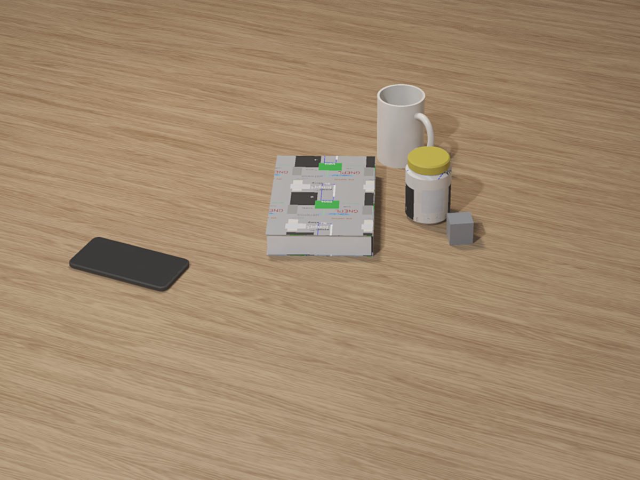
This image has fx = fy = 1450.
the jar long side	0.11 m
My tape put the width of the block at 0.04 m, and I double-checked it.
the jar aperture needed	0.07 m
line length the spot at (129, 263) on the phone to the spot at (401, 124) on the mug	0.5 m
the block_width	0.04 m
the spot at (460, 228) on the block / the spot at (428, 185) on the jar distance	0.08 m
